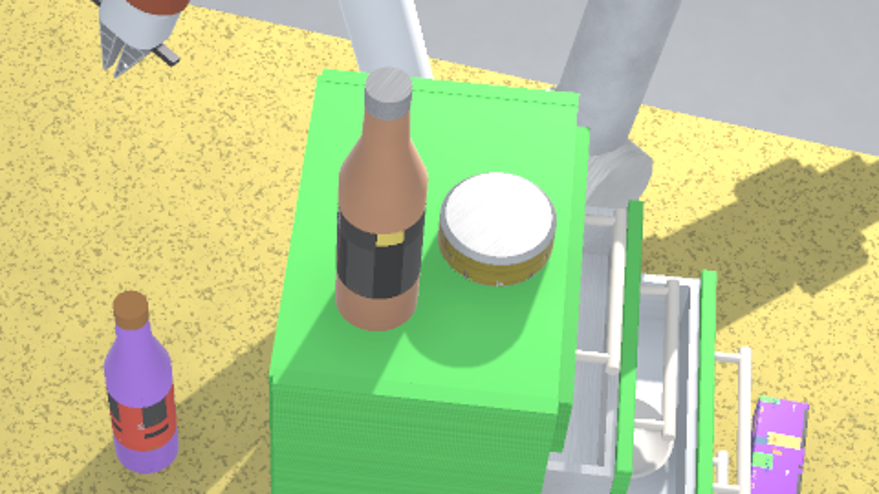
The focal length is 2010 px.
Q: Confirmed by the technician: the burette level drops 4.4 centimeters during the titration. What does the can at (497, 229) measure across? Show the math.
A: Distance ≈ 145.2 cm
Opposite edges: (438, 229), (555, 229)
Apparent span = 555 - 438 = 117 px
True span = distance × apparent span / focal length = 145.2 × 117 / 2010 = 8.5 cm
